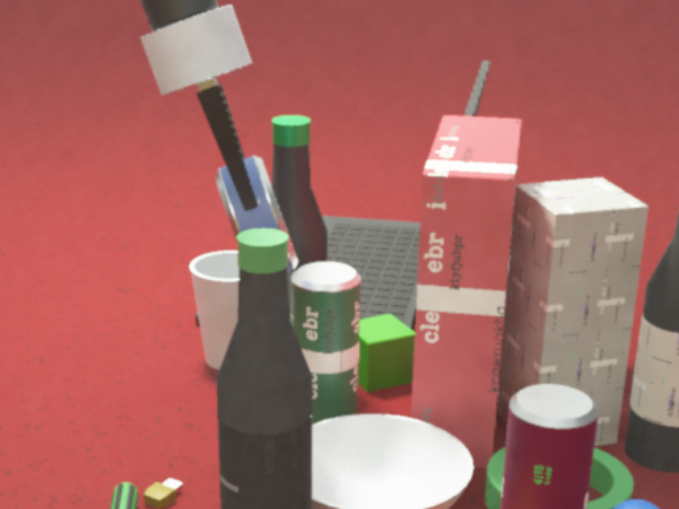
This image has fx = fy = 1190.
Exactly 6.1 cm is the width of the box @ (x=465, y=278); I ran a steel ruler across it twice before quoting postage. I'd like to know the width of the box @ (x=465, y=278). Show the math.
Real size = 6.1 cm (your figure)
So the width is 6.1 cm.
